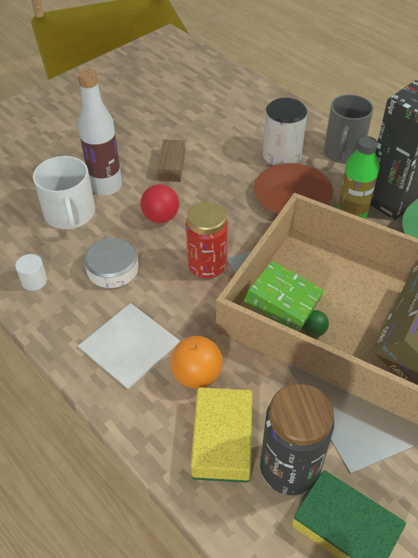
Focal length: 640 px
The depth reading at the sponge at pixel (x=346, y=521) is 76.1 centimeters.
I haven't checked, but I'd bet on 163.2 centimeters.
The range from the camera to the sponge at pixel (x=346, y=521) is 76.1 centimeters.
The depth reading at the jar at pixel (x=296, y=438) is 70 centimeters.
